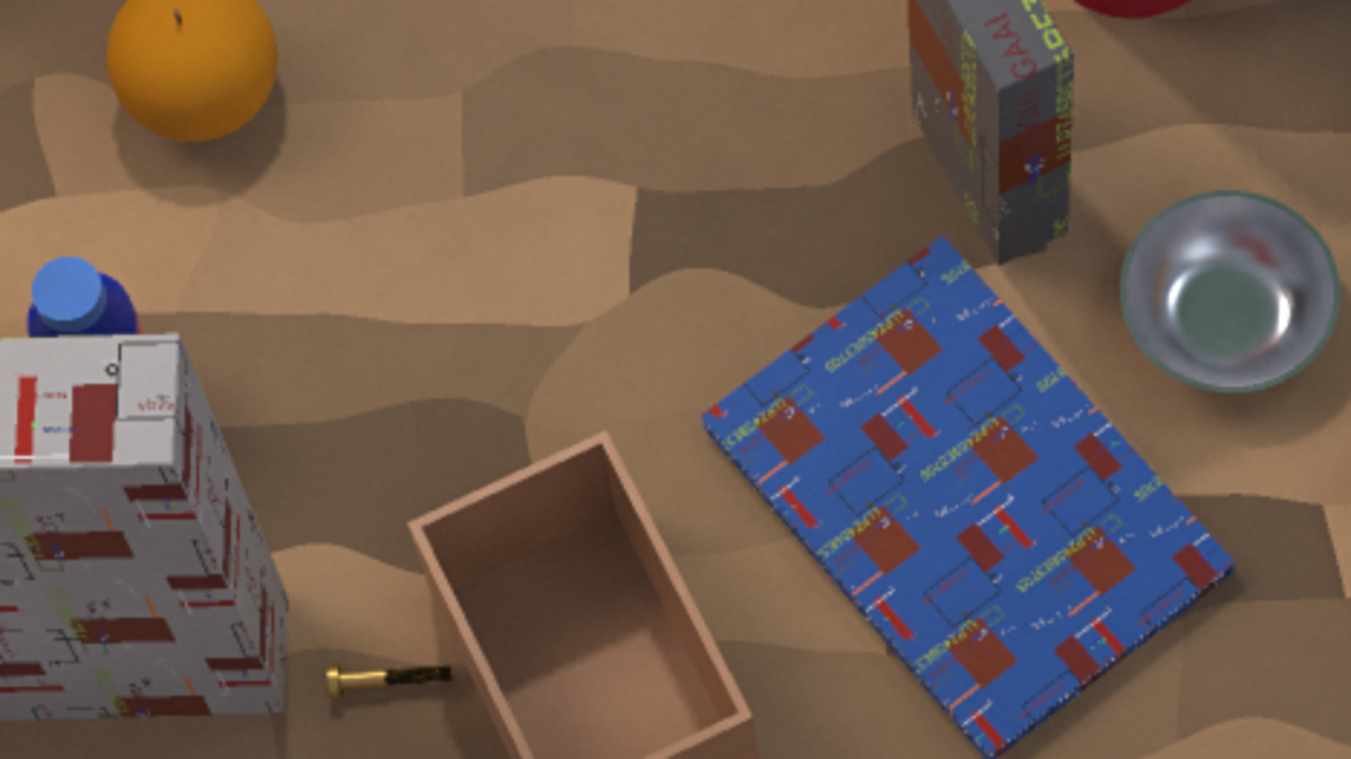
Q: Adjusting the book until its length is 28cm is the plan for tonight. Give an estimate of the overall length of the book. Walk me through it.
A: Depth ≈ 206.9 cm
Endpoints: (824, 325), (1112, 663)
Span in the image = sqrt((1112 - 824)^2 + (663 - 325)^2) = 444 px
Focal length ≈ 4700 px
Actual span = depth * span in the image / focal length = 206.9 * 444 / 4700 = 19.5 cm
